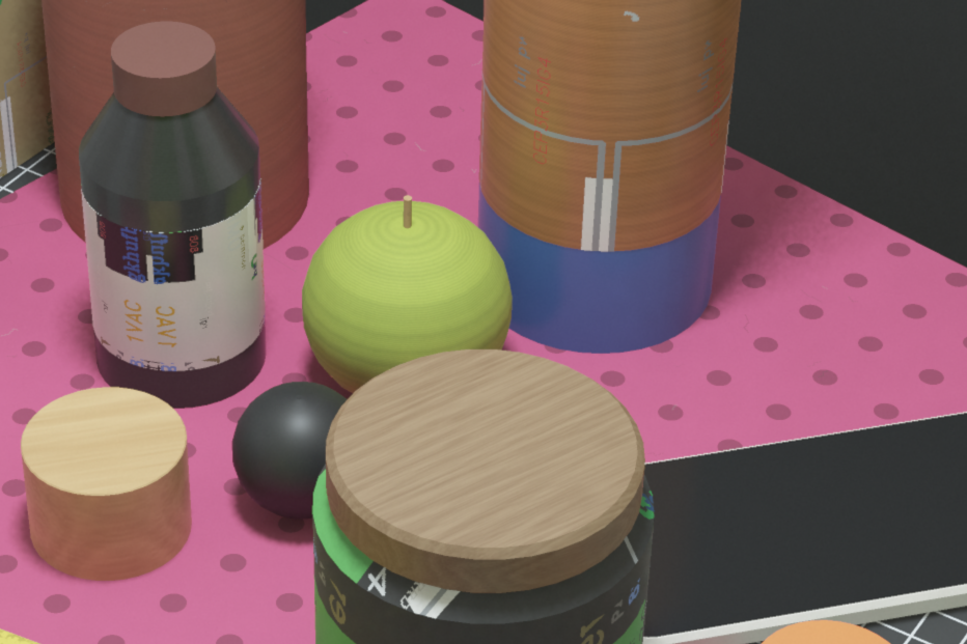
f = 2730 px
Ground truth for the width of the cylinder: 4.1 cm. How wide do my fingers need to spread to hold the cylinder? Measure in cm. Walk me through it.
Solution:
Physical size = 4.1 cm, as given
No estimate is needed, so the answer is 4.1 cm.
